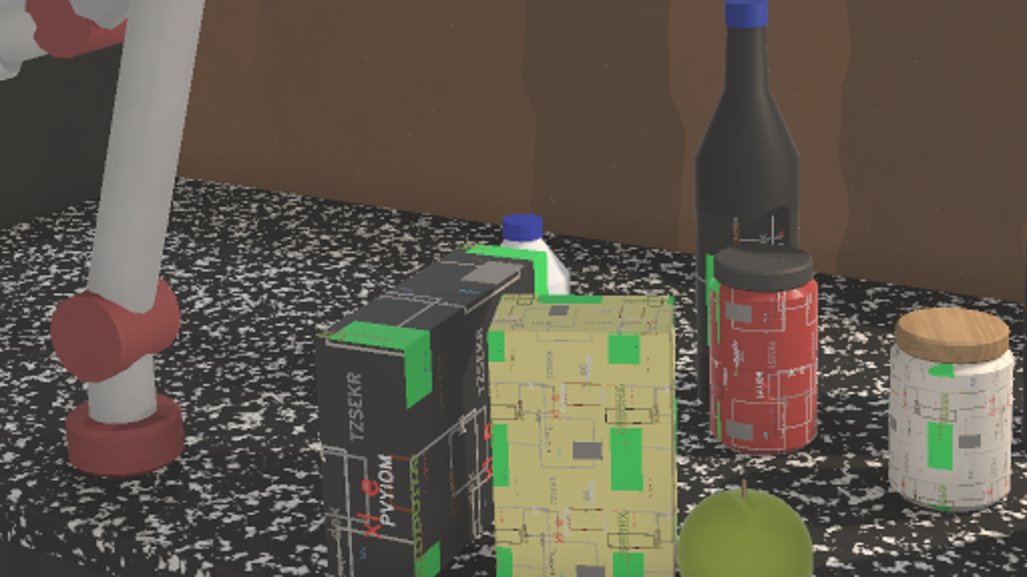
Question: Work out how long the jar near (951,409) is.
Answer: Around 129 mm

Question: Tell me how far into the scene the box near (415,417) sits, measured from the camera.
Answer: Around 1108 mm

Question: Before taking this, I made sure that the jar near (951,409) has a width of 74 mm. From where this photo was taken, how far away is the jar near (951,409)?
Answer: Around 1179 mm

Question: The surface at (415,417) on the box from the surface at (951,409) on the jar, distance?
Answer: Around 347 mm

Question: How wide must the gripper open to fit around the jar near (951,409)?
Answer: 74 mm

